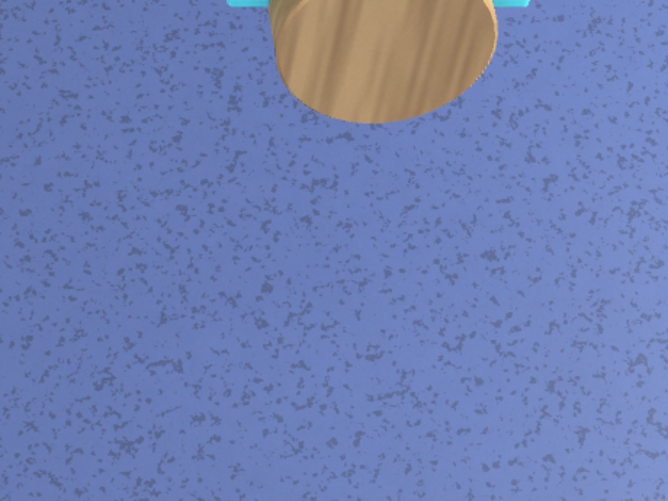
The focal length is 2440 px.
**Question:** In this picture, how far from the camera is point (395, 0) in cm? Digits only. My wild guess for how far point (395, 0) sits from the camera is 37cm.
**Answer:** 43.3

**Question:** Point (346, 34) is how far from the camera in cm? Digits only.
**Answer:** 43.7

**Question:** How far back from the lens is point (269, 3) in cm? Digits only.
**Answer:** 44.4

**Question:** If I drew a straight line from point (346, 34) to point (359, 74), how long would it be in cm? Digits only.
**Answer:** 1.1

